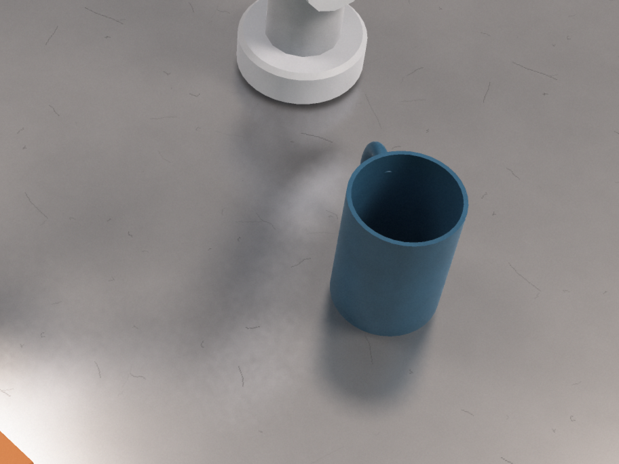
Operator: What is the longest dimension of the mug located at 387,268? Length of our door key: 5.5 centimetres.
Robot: Somewhere around 12.9 centimetres.
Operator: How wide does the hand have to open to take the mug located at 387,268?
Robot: It's about 7.5 centimetres across.
